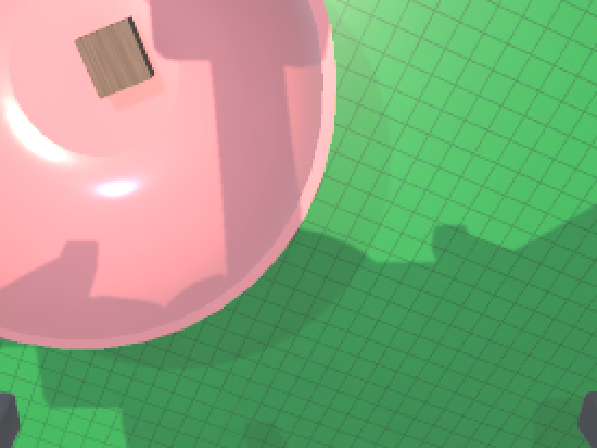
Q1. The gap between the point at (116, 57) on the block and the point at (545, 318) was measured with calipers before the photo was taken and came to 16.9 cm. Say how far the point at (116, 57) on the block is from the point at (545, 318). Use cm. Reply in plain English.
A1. Measured point to point, the point at (116, 57) on the block and the point at (545, 318) are 16.9 cm apart.

